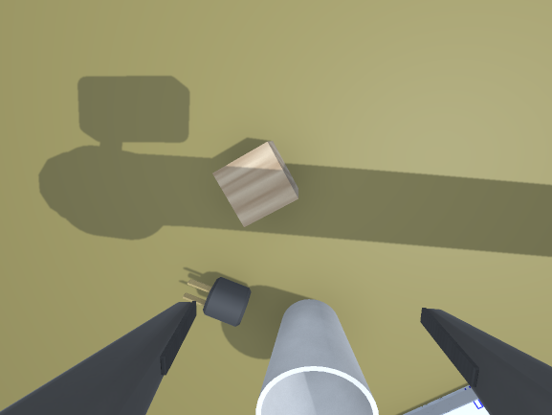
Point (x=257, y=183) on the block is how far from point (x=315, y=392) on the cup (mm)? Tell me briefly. About 159mm.
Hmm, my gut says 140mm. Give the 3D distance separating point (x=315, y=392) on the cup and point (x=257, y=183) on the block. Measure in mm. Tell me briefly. My estimate is 159mm.
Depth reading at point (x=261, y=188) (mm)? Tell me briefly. Approximately 192mm.
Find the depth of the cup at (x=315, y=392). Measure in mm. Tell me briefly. The cup at (x=315, y=392) sits about 221mm away.
